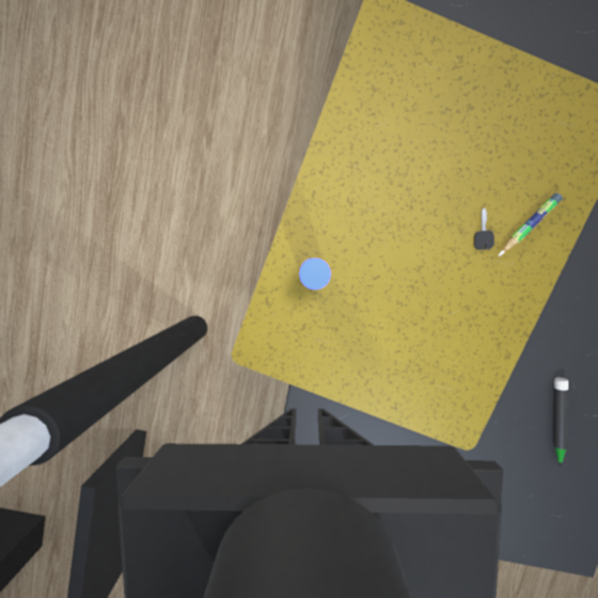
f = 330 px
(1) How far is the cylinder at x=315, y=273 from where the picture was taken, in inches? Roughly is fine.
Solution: 15 inches
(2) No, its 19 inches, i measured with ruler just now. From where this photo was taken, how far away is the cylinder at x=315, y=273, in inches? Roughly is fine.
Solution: 19 inches
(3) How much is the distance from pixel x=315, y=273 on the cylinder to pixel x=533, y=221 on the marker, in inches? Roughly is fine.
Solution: 15 inches
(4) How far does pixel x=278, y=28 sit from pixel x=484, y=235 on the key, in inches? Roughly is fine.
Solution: 54 inches
